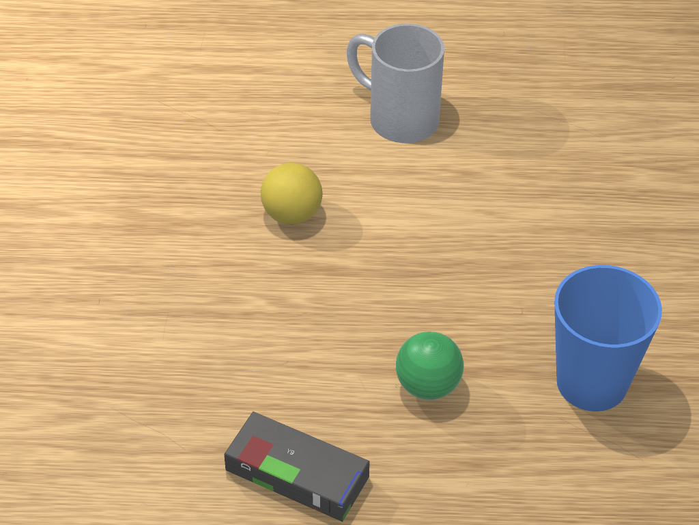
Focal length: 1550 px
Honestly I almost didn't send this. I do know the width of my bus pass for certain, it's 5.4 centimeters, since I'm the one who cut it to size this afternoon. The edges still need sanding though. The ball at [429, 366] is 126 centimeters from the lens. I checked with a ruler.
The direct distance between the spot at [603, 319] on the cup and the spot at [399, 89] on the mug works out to 31 centimeters.
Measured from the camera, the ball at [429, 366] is 126 centimeters away.
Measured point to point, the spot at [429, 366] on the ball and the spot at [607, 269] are 16 centimeters apart.
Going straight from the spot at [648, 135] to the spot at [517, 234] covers 19 centimeters.
